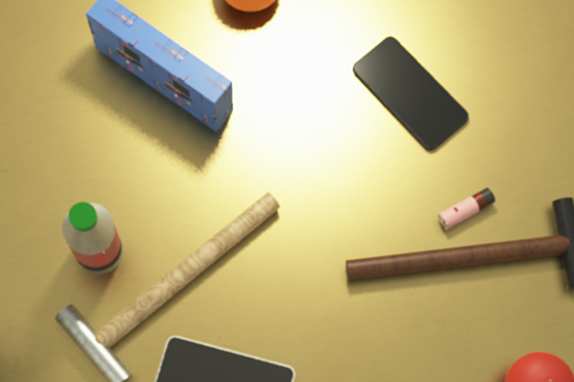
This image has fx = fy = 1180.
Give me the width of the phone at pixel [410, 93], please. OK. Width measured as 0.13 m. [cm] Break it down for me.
True size ≈ 13.0 cm (given)
There's nothing to calculate: the width is 13.0 cm.
